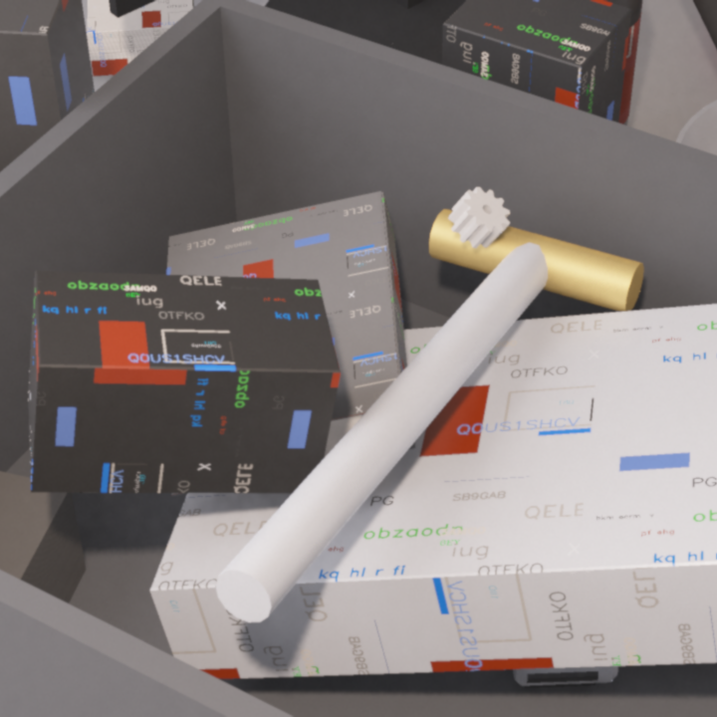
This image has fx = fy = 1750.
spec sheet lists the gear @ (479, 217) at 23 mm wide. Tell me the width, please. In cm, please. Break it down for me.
Real size = 2.3 cm (as stated)
No estimate is needed, so the answer is 2.3 cm.
